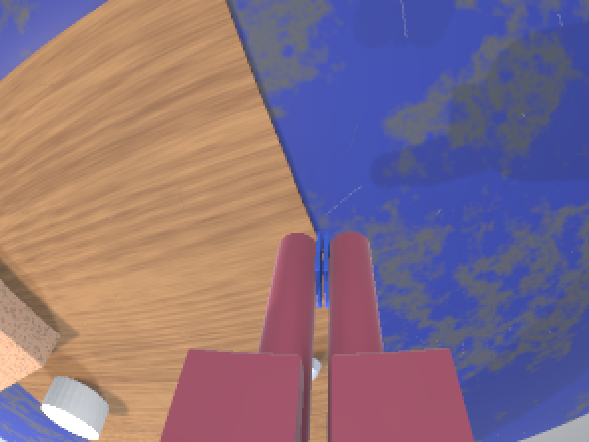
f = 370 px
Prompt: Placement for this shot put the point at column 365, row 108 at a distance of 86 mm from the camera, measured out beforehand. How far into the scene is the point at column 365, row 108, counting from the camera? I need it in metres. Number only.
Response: 0.086

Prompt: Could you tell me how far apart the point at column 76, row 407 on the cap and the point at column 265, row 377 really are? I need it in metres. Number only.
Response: 0.192

